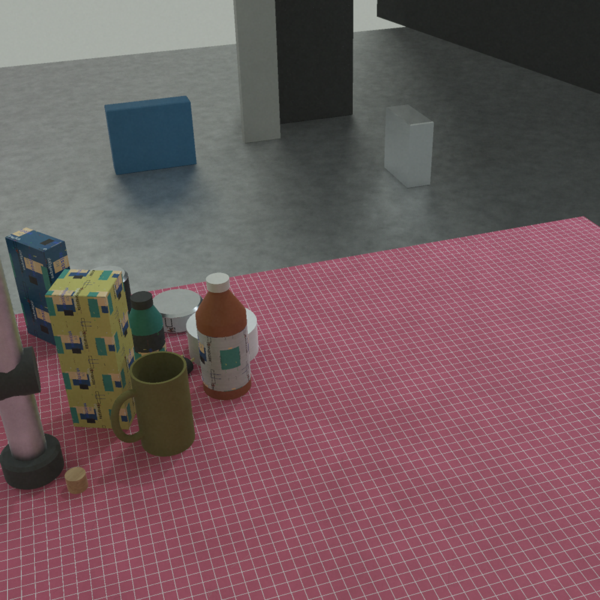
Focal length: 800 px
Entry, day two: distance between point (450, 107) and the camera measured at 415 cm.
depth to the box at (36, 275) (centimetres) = 115.9
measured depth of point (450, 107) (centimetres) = 415
